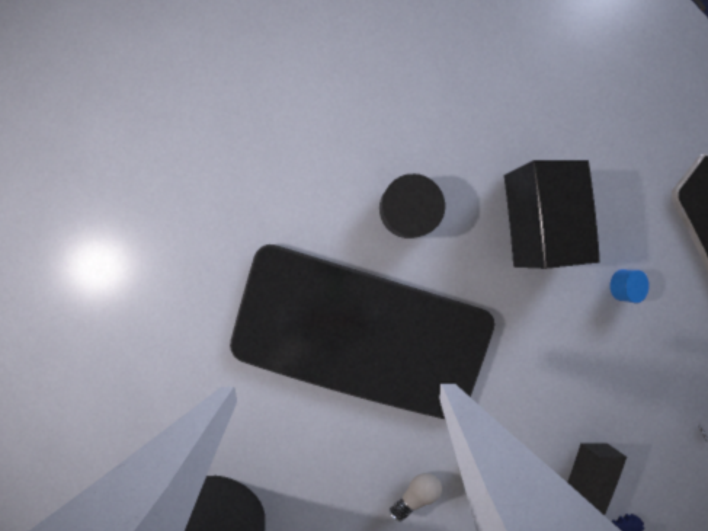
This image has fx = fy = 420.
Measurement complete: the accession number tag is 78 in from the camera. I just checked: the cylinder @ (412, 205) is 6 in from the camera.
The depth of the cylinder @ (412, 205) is 6 in.
